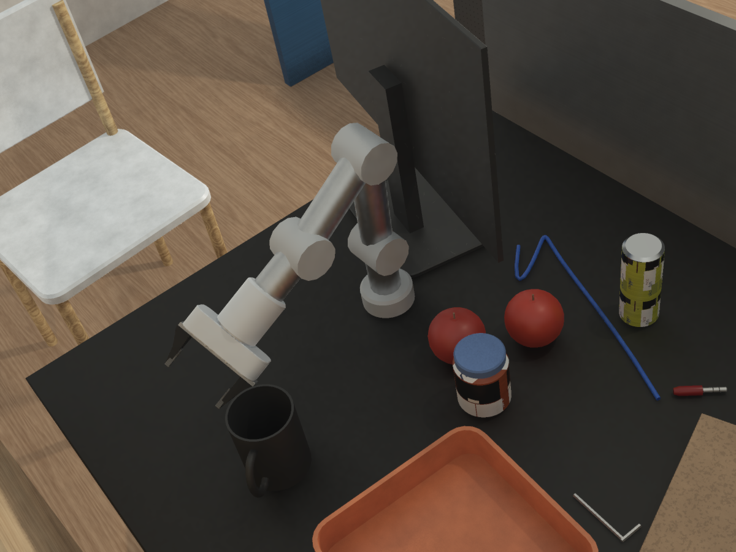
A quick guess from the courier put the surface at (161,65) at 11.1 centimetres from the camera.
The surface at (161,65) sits 344.7 centimetres from the camera.
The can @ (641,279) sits 123.9 centimetres from the camera.
